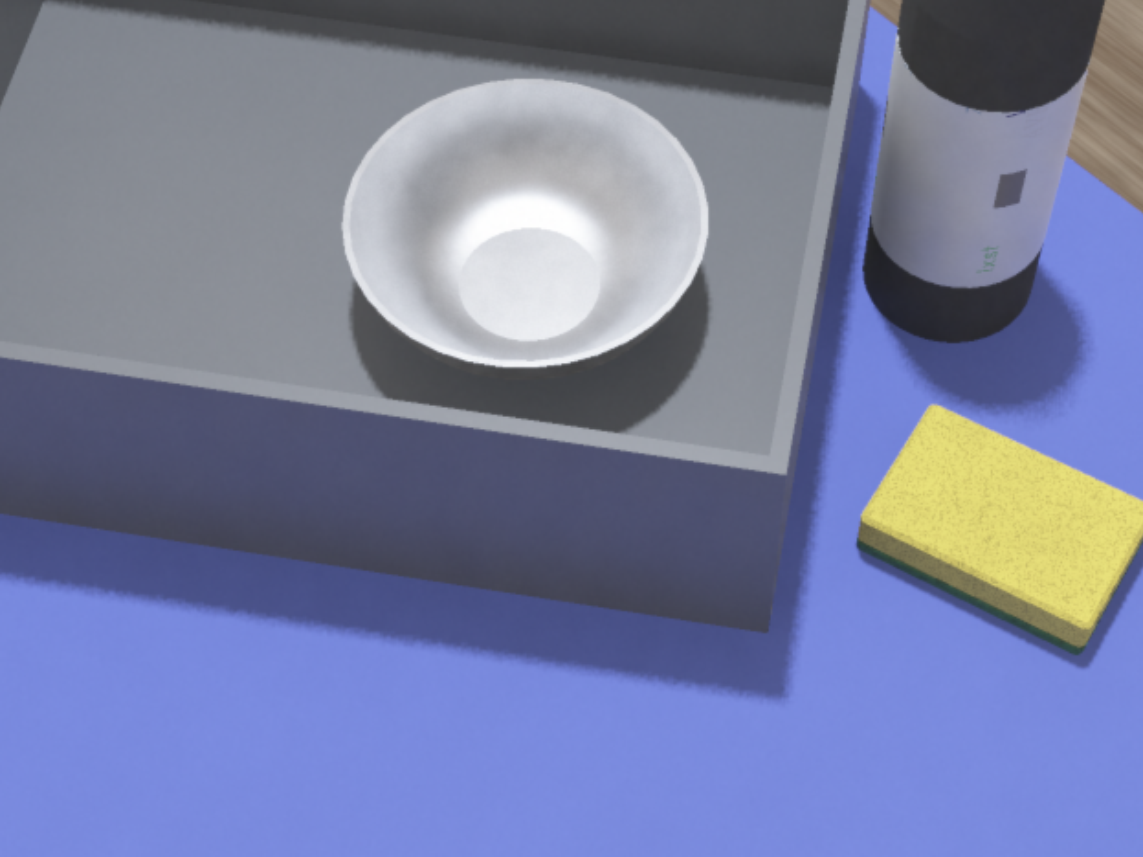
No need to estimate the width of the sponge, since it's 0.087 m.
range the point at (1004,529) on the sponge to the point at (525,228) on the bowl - 0.325 m.
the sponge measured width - 0.087 m.
